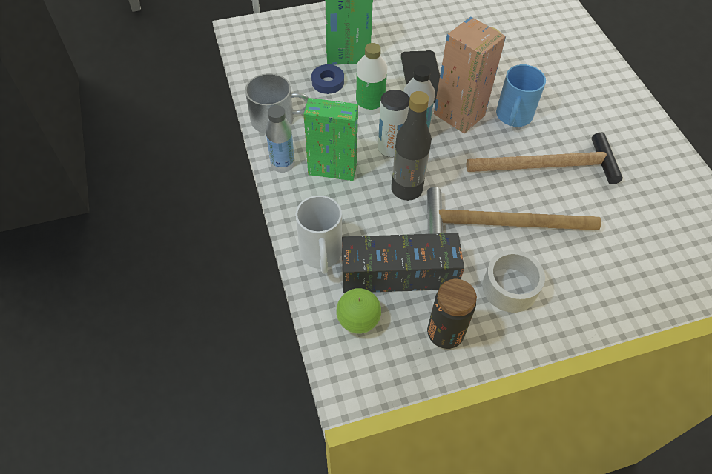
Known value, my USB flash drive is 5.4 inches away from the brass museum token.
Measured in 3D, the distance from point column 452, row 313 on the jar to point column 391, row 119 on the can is 15.8 inches.
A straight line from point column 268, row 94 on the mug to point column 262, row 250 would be 36.7 inches long.
